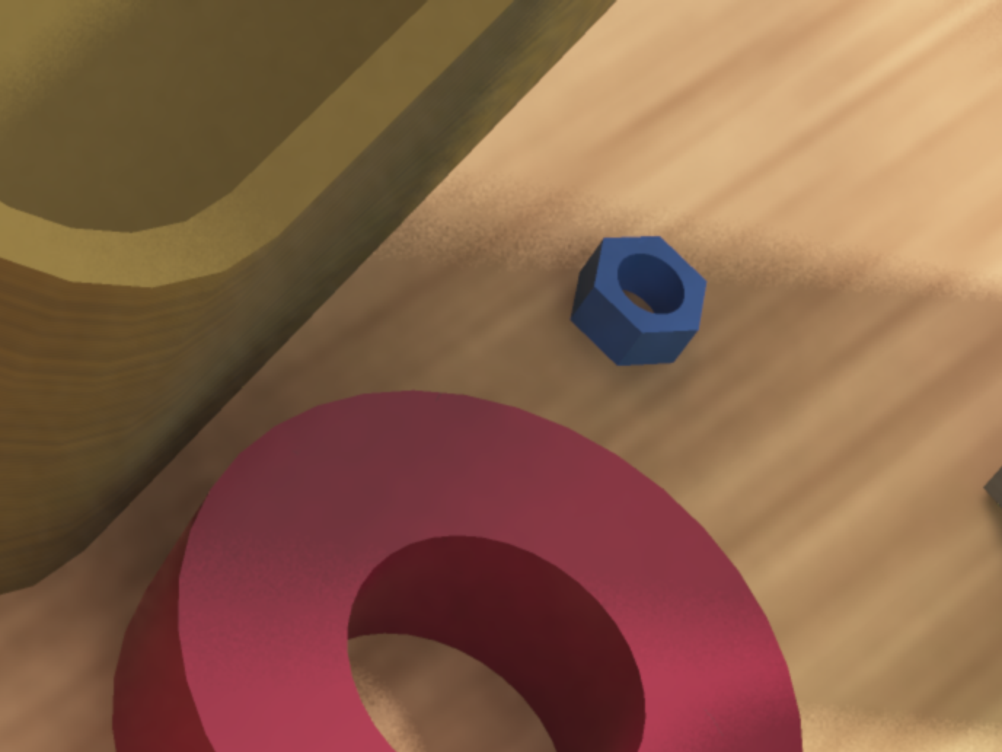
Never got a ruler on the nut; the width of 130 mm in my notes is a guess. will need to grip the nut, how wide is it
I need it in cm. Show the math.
Distance: about 47.7 cm
Opposite edges: (592, 256), (684, 345)
Apparent span = sqrt((684 - 592)^2 + (345 - 256)^2) = 128 px
Focal length: about 4310 px
Actual span = distance * apparent span / focal length = 47.7 * 128 / 4310 = 1.4 cm
